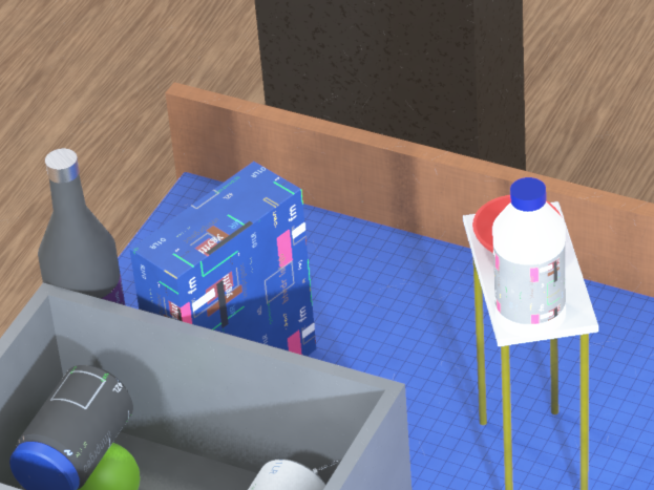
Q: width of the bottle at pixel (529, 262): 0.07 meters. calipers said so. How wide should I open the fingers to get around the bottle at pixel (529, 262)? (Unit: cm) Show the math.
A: True span ≈ 7.0 cm (as stated)
No estimate is needed, so the answer is 7.0 cm.
